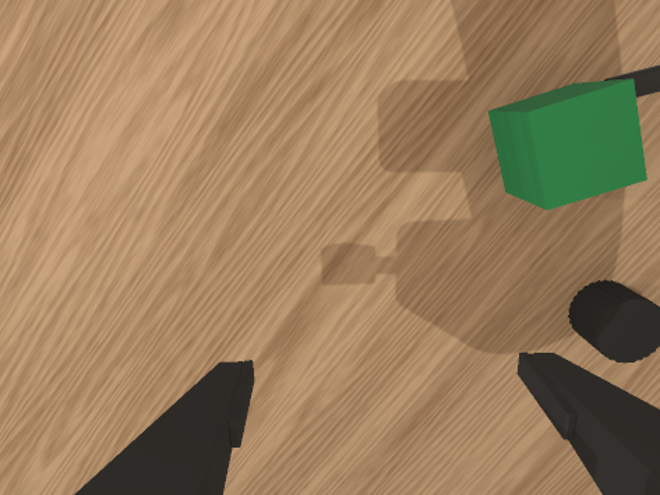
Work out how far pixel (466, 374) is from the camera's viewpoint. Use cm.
32.2 cm
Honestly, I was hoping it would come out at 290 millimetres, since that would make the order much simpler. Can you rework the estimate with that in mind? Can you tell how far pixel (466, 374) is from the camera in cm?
32.2 cm
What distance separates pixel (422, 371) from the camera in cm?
32 cm
